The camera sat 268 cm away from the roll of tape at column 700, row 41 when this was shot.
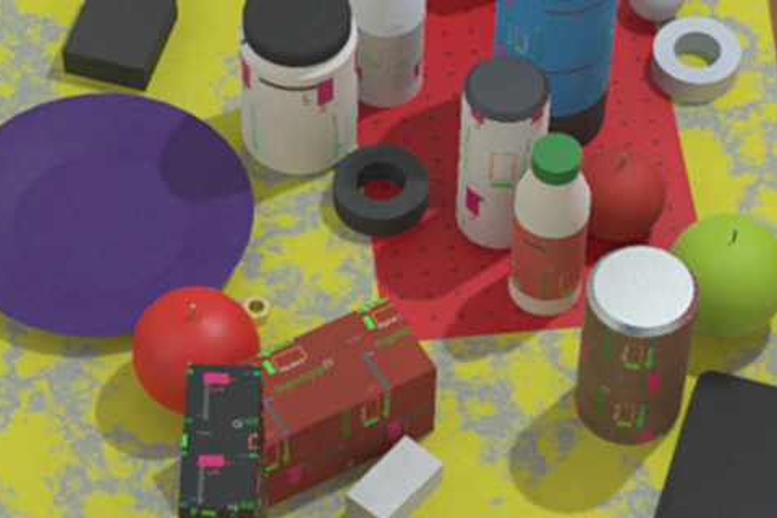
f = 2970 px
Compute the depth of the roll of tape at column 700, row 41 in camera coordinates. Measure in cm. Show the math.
Depth = 268.0 cm (from the question)
Answer: 268.0 cm
